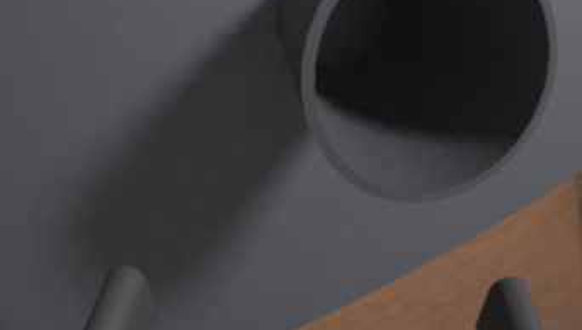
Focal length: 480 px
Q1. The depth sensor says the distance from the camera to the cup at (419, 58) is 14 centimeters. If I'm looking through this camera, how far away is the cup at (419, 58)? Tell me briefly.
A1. From what you told me, 14 centimeters.

